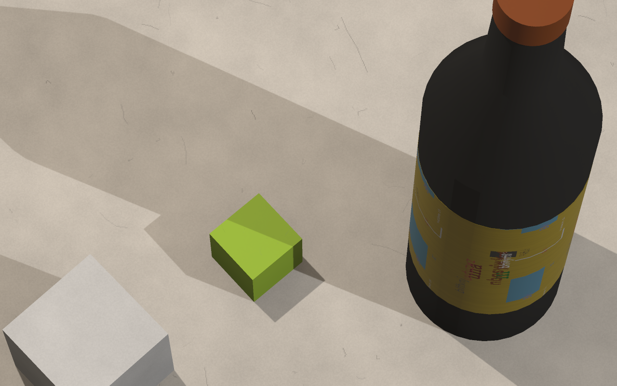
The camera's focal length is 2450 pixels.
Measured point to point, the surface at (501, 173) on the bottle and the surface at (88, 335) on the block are 23.2 centimetres apart.
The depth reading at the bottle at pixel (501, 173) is 100.3 centimetres.
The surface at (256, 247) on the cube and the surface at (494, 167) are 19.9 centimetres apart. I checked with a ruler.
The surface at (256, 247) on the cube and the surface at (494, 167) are 19.9 centimetres apart.
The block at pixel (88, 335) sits 113 centimetres from the camera.
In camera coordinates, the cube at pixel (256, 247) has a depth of 117 centimetres.
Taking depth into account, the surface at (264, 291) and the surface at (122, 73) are 13.8 centimetres apart.
